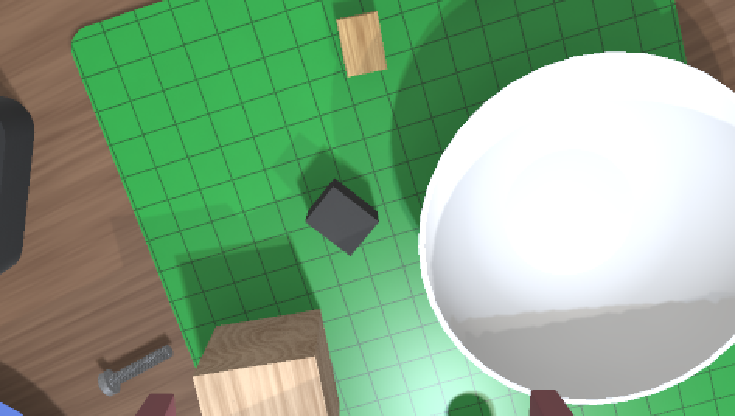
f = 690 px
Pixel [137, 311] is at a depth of 41 cm.
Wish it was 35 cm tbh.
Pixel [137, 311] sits 41 cm from the camera.
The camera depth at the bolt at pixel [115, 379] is 40 cm.
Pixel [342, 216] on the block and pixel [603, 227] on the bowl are 15 cm apart.
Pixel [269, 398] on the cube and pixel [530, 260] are 17 cm apart.
